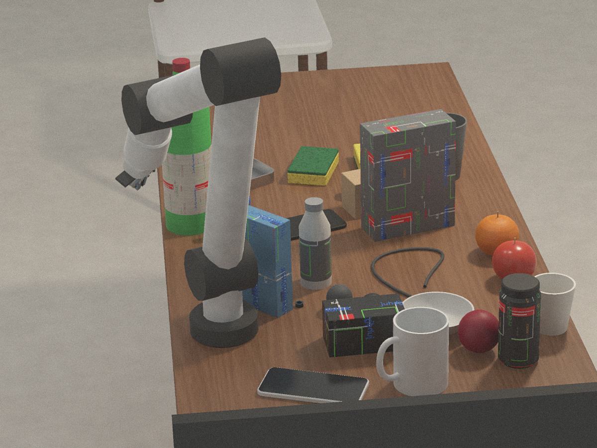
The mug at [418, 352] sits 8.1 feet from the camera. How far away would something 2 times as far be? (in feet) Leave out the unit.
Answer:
16.2
